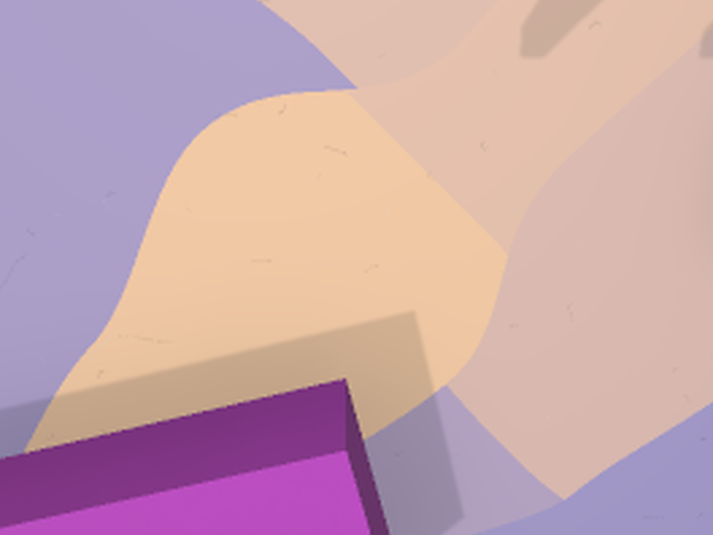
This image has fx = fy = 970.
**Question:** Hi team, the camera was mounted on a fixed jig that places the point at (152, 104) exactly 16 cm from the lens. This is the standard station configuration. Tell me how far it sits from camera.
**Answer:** 16 cm.

